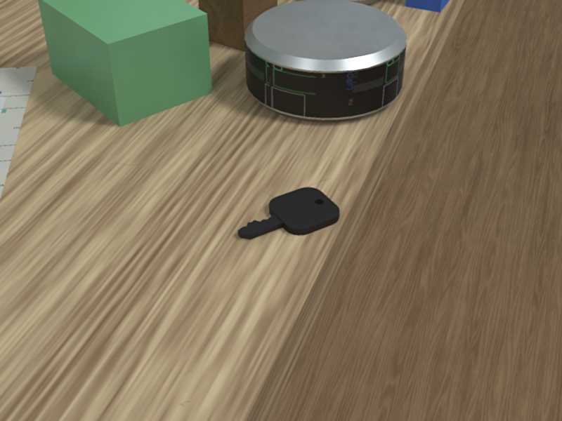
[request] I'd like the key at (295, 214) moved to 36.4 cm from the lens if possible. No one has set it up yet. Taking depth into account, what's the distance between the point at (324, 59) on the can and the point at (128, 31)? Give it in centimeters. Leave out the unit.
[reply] 9.6
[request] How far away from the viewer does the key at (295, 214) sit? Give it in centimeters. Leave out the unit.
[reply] 33
